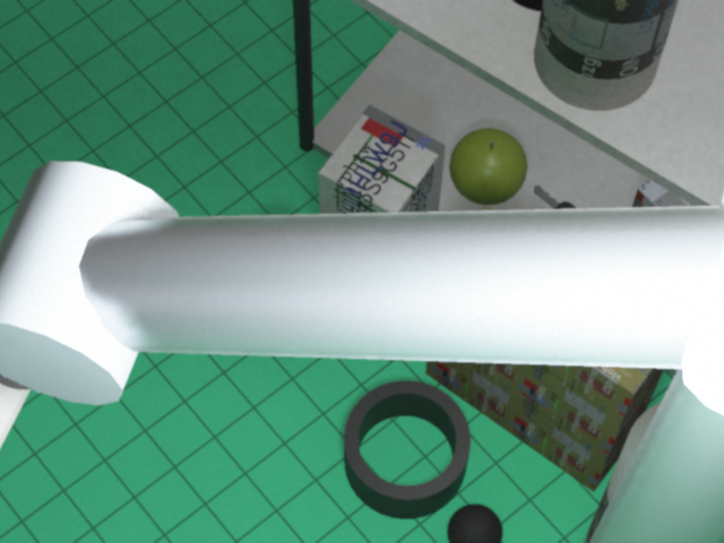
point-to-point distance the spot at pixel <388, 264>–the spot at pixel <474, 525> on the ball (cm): 65
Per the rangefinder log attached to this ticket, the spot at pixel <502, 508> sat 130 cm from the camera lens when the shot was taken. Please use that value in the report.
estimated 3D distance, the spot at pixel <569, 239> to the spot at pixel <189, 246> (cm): 17
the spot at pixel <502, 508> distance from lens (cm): 130
